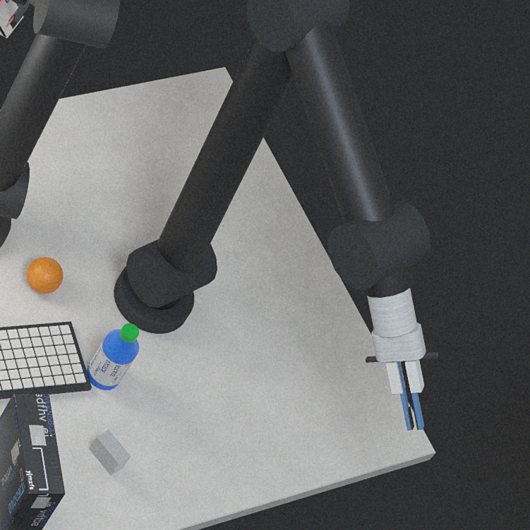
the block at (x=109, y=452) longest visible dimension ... 7 centimeters
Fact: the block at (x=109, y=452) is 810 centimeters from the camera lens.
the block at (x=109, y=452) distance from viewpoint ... 810 centimeters
